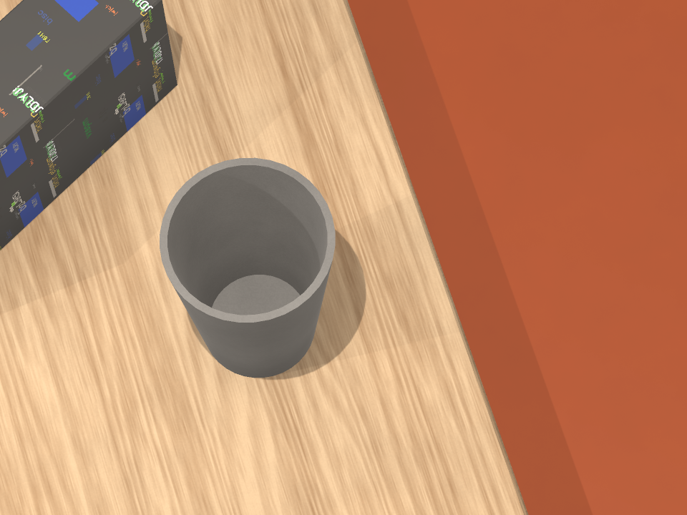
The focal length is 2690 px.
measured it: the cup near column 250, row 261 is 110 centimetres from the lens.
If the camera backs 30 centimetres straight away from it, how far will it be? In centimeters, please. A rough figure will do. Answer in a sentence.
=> It works out to 140 centimetres.
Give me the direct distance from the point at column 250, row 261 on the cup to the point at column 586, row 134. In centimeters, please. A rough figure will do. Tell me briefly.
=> 106 centimetres
